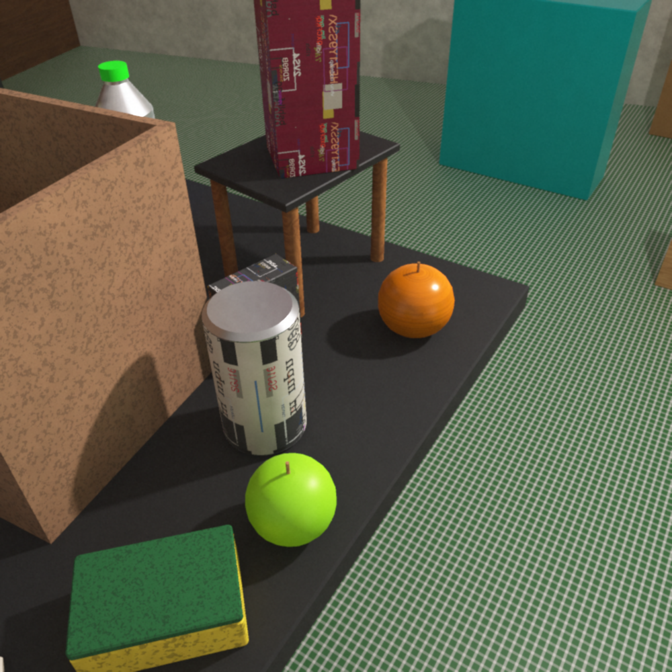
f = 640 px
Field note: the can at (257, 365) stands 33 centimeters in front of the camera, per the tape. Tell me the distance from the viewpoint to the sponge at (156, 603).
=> 28.2 centimeters.
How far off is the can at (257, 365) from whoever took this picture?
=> 33 centimeters.
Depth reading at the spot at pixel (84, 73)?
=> 292.8 centimeters.
